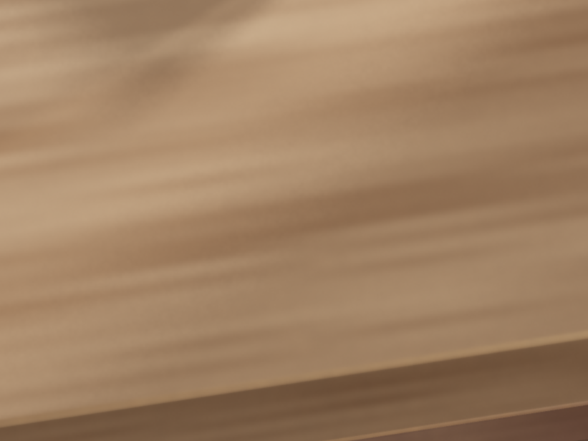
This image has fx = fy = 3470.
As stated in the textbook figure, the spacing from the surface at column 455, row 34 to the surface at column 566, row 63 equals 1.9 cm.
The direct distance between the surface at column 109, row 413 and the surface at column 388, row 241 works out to 24.5 cm.
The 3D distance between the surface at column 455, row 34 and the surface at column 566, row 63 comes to 1.9 cm.
